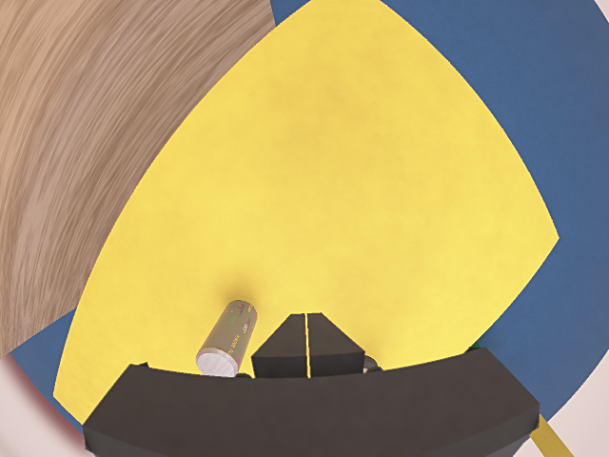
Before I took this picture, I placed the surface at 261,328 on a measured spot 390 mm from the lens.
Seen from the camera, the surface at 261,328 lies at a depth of 390 mm.
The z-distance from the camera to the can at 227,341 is 274 mm.
